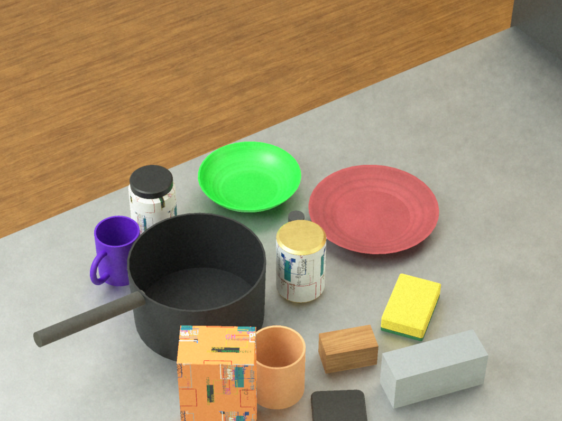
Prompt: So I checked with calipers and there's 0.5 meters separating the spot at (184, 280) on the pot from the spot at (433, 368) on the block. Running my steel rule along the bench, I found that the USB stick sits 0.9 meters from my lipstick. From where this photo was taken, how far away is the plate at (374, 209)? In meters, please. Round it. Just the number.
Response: 2.6

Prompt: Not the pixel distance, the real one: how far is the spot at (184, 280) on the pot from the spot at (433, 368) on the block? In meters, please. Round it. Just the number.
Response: 0.5

